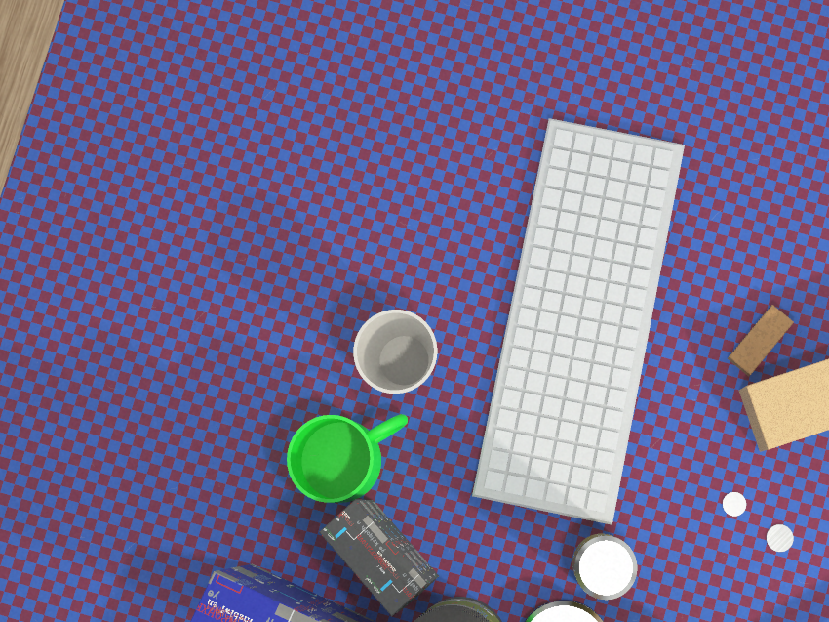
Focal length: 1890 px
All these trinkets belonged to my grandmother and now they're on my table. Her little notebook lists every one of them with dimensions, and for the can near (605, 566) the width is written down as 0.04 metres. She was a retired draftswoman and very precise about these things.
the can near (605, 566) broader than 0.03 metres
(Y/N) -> Y
